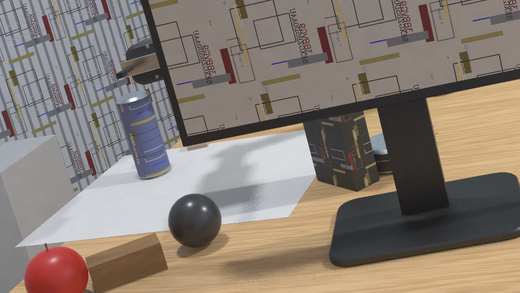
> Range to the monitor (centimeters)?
The monitor sits about 102.4 centimetres away.
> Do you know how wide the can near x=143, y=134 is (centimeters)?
5.2 centimetres
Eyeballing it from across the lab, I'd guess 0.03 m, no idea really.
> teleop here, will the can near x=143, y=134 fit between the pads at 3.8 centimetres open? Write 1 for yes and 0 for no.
0
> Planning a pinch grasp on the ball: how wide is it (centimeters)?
Around 6.5 centimetres, I'd say.
